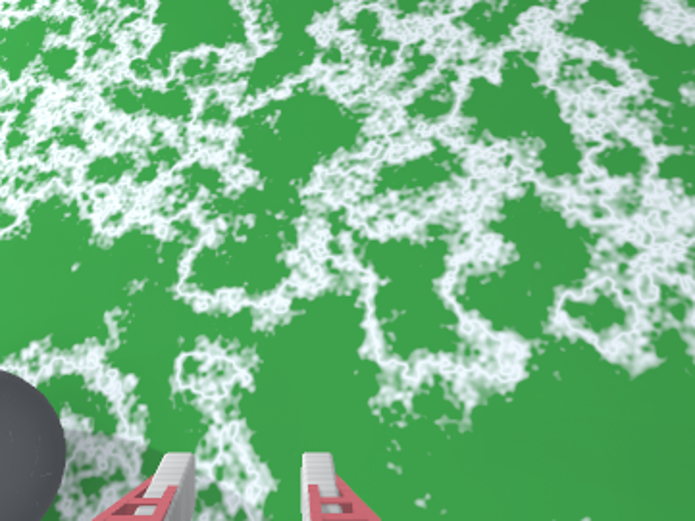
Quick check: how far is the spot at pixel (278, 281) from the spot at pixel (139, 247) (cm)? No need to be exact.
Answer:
7
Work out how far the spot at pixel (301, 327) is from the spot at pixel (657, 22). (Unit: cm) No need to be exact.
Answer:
20
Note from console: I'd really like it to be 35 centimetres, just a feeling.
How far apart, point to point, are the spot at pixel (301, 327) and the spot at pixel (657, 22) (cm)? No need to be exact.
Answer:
20
